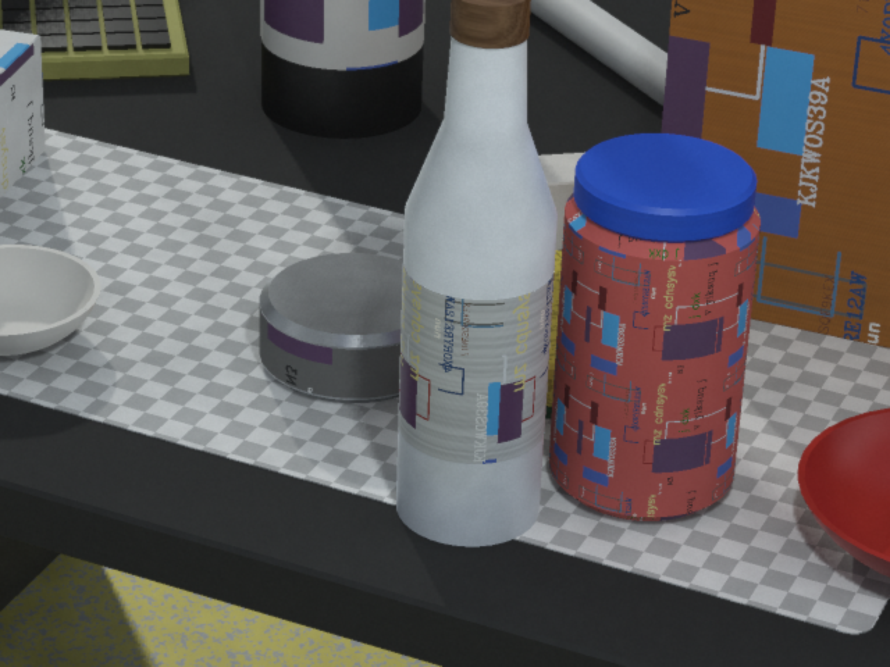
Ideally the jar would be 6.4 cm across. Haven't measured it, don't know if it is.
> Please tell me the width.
about 7.8 cm
